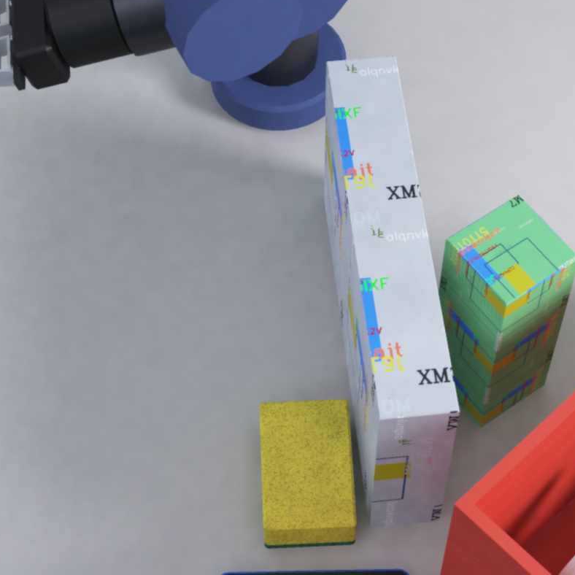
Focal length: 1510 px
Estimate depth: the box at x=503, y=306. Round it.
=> 1.08 m
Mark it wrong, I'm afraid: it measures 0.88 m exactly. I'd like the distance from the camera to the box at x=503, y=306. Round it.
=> 0.88 m
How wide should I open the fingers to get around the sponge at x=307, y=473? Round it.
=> 0.06 m
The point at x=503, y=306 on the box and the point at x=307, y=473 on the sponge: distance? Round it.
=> 0.17 m
